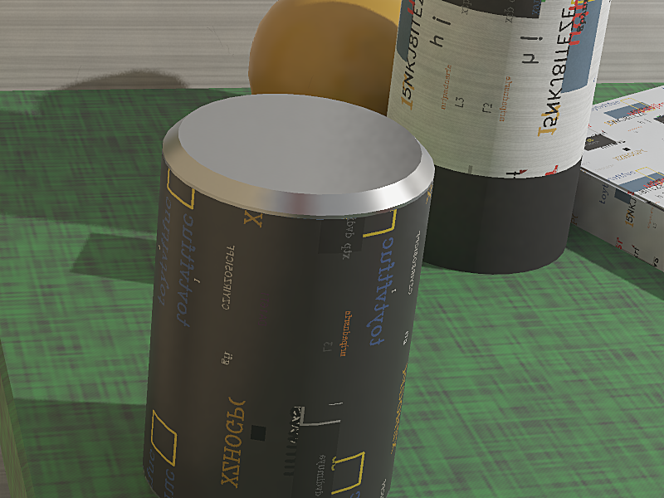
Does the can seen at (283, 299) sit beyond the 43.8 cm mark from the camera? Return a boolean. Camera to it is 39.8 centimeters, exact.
False
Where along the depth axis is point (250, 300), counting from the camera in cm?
40 cm.
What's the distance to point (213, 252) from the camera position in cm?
39.9 cm.
